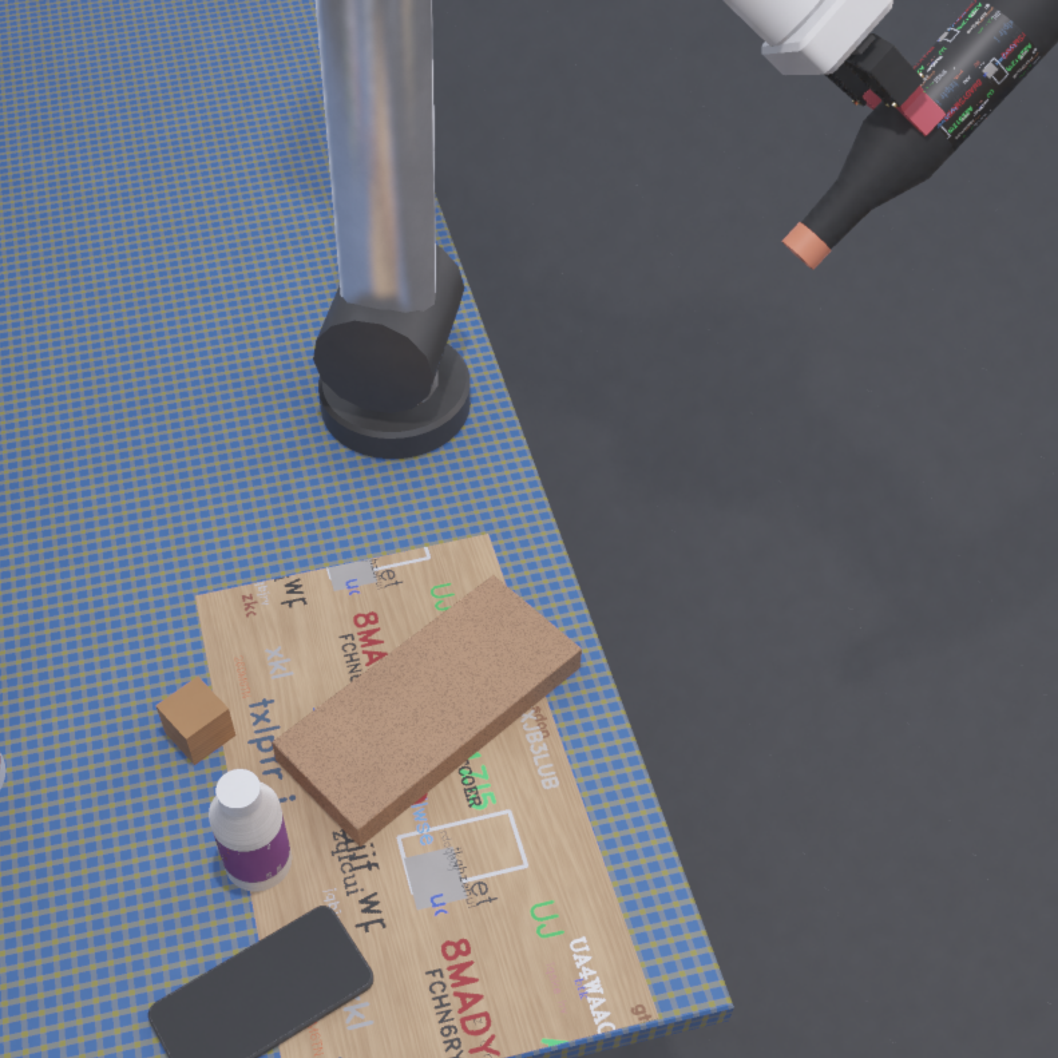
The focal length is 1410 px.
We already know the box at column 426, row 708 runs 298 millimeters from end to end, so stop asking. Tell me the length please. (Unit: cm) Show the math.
Real size: about 29.8 cm (as stated)
There's nothing to calculate: the length is 29.8 cm.
